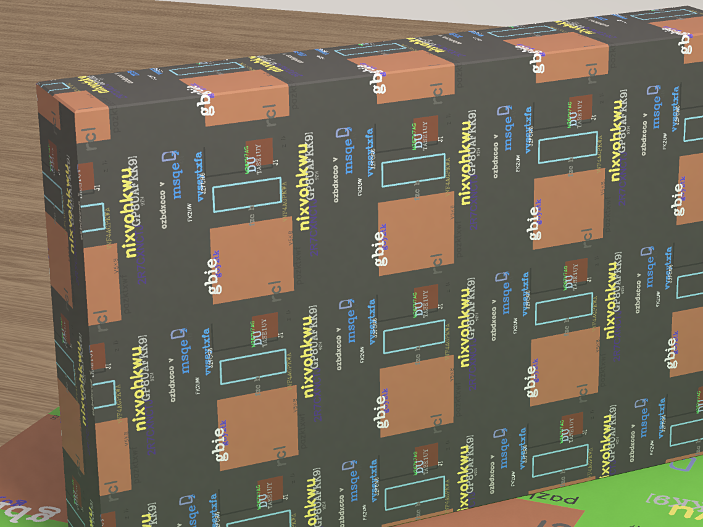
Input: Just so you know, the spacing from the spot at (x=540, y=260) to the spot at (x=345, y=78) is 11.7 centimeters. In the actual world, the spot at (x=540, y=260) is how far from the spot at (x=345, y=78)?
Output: 11.7 centimeters.
